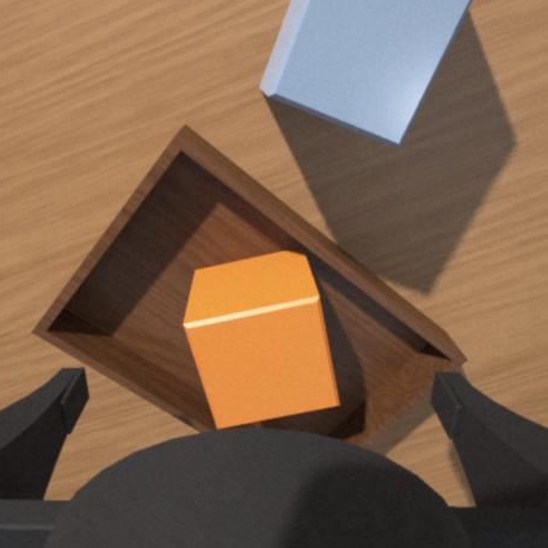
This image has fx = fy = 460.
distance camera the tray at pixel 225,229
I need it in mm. 179 mm.
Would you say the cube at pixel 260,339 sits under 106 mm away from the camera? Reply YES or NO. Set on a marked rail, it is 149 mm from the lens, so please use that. NO.
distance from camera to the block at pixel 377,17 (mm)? 103 mm.
